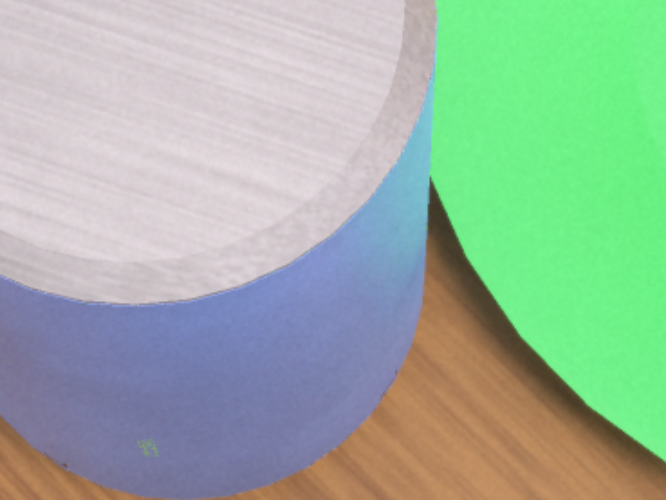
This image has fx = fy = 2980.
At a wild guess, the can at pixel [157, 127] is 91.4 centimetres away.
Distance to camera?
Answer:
36.2 centimetres.
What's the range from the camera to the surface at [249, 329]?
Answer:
37.8 centimetres.
